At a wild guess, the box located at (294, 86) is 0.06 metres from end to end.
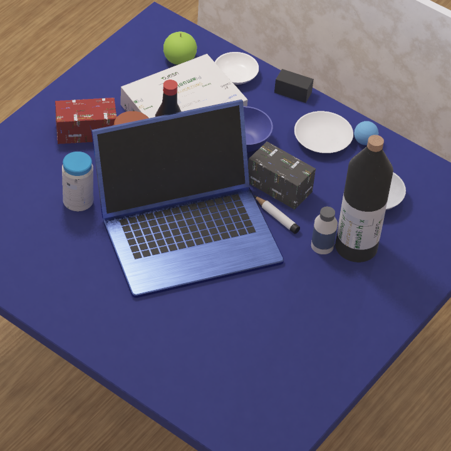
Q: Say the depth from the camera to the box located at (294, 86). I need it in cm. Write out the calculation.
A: True size ~ 8.5 cm
Edges: (275, 80), (311, 91)
Apparent size = sqrt((311 - 275)**2 + (91 - 80)**2) = 38 px
Focal length ~ 1530 px
Distance = focal length * true size / apparent size = 1530 * 8.5 / 38 = 342.2 cm
